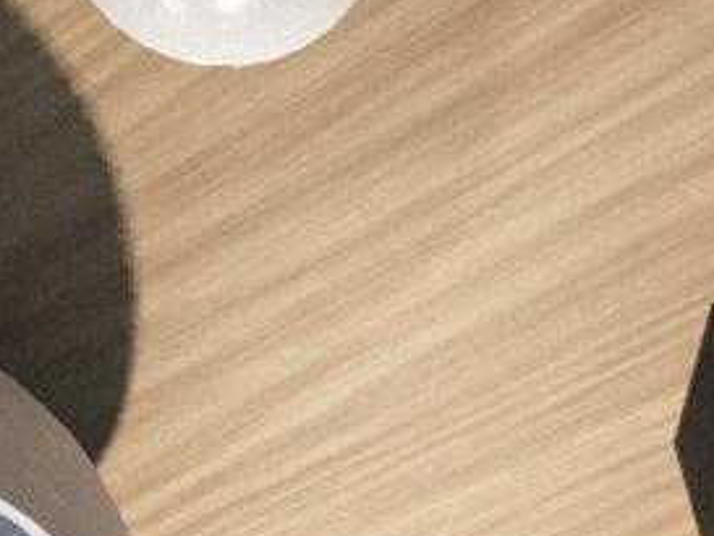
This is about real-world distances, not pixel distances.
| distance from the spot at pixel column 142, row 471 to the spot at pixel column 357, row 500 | 6 cm |
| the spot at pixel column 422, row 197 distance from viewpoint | 26 cm |
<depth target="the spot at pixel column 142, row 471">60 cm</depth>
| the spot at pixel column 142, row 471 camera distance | 60 cm |
